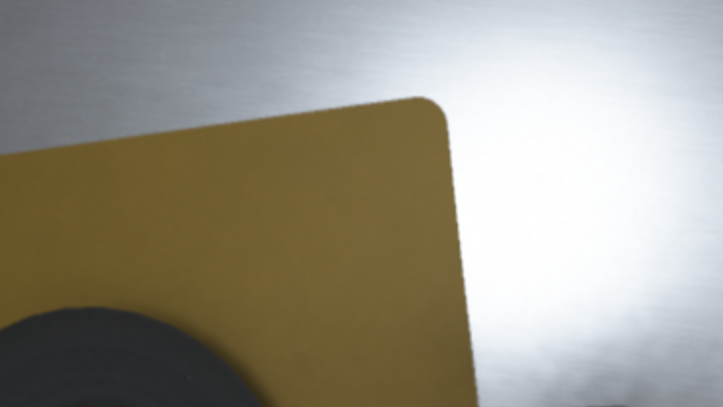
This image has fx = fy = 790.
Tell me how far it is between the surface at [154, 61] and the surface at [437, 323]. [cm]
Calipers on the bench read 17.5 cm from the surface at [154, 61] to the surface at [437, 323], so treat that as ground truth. Taking depth into account, the surface at [154, 61] and the surface at [437, 323] are 17.5 cm apart.
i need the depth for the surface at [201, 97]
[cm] The distance from the camera to the surface at [201, 97] is 36.4 cm.
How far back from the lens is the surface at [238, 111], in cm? Relative to the camera, the surface at [238, 111] sits at a depth of 35.9 cm.
